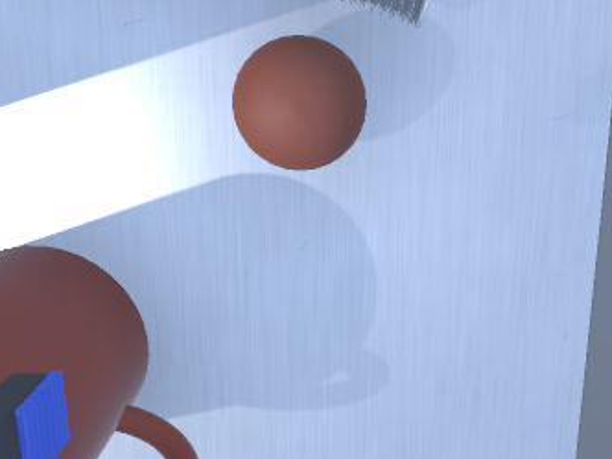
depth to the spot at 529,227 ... 24 centimeters
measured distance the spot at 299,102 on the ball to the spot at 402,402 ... 13 centimeters
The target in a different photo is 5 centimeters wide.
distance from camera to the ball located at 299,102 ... 19 centimeters
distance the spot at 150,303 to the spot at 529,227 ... 14 centimeters
